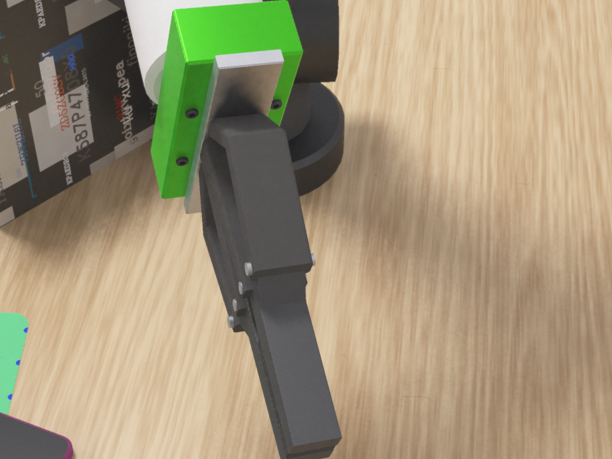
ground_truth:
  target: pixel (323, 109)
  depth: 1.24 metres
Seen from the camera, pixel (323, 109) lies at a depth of 1.24 metres.
